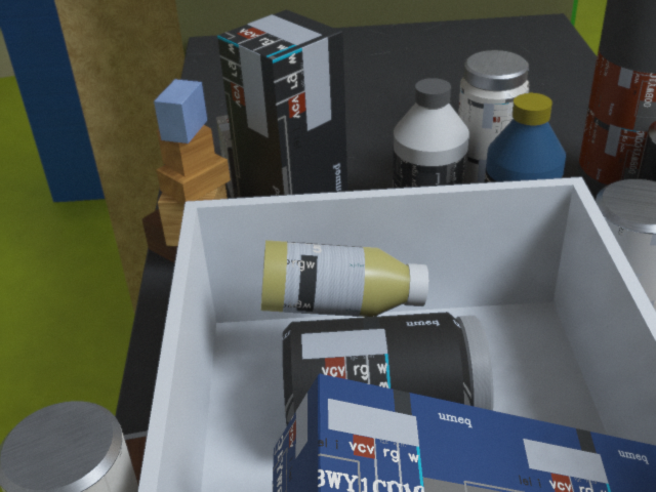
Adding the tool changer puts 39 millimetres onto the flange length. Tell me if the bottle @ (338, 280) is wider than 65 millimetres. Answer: No
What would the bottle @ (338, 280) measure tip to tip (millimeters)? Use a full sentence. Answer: The longest visible dimension of the bottle @ (338, 280) is 115 millimetres.
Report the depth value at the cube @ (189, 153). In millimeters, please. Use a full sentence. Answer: The z-distance from the camera to the cube @ (189, 153) is 654 millimetres.
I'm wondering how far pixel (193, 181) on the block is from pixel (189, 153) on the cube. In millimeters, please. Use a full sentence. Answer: A string stretched from pixel (189, 153) on the cube to pixel (193, 181) on the block would measure 25 millimetres.
